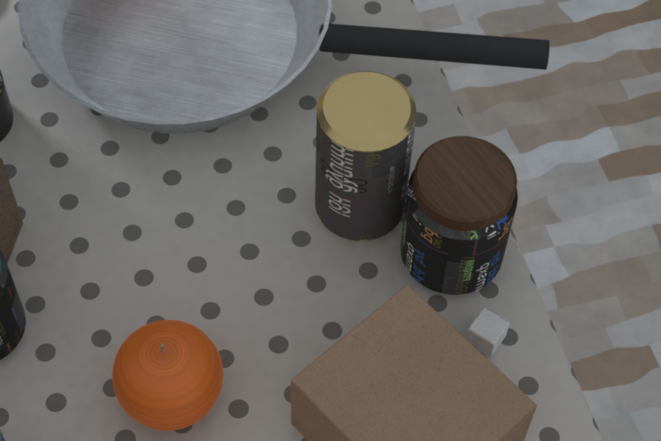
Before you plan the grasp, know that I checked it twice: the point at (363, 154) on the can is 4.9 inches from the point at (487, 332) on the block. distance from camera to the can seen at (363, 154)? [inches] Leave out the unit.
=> 28.6
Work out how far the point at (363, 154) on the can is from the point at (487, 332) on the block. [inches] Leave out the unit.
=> 4.9
